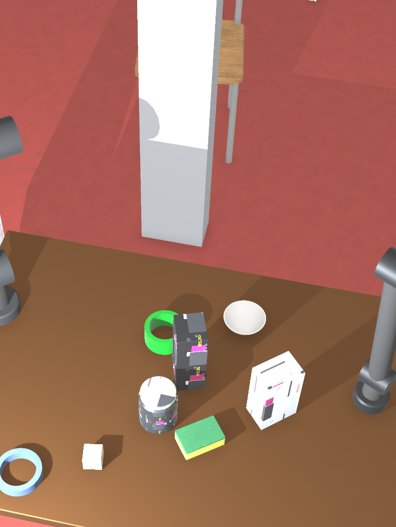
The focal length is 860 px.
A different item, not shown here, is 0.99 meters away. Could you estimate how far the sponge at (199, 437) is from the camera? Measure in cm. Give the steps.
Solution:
Real size ≈ 9.9 cm
Edge pixels: (179, 445), (220, 428)
Size in the image = sqrt((220 - 179)^2 + (445 - 428)^2) = 44 px
Depth = focal length * real size / size in the image = 860 * 9.9 / 44 = 193.5 cm
